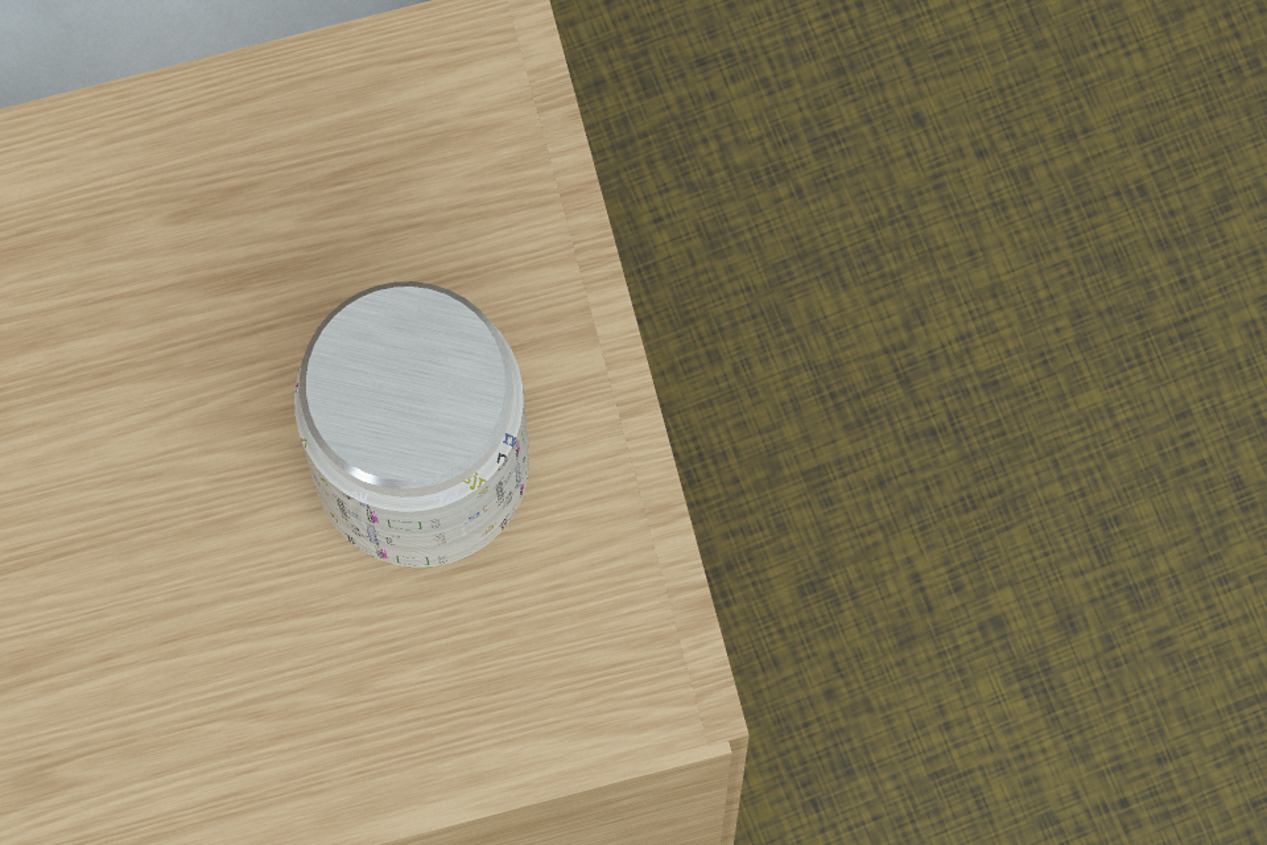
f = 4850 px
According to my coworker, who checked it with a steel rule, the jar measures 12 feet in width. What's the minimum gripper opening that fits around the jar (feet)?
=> I think there's been a mix-up: it looks like 0.2 feet, not 12 feet.
